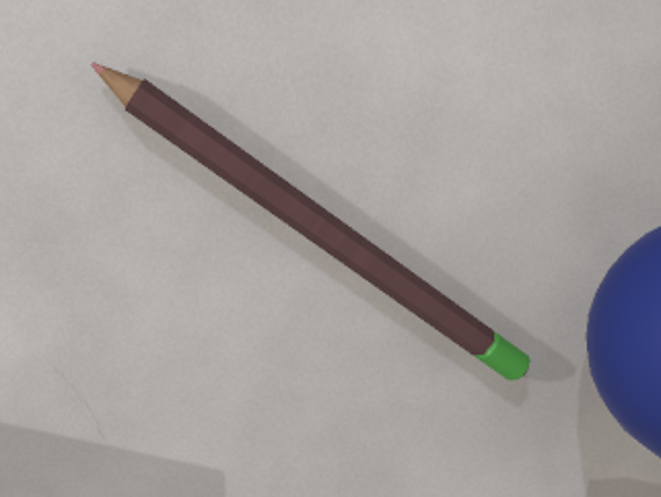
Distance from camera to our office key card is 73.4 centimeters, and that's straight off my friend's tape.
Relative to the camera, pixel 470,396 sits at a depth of 18.4 centimeters.
